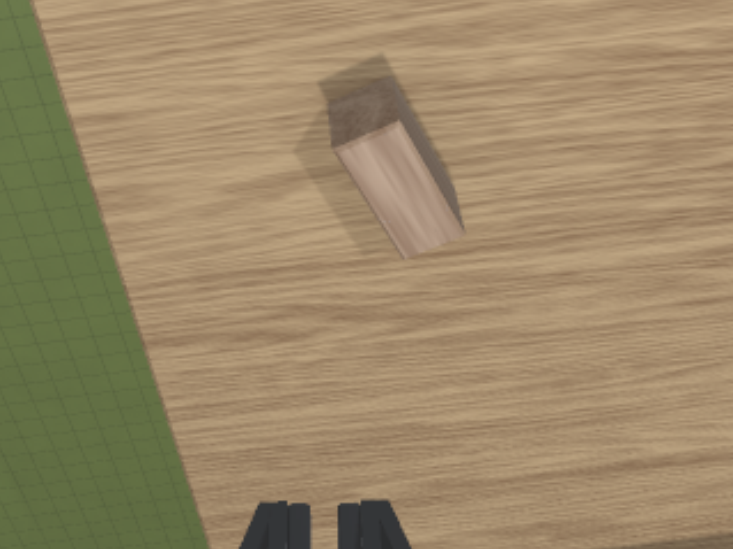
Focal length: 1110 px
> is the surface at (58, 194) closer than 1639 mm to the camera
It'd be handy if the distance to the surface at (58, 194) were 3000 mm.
yes
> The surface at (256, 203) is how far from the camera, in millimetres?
422 mm
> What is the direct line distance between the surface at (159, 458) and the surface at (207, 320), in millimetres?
1405 mm
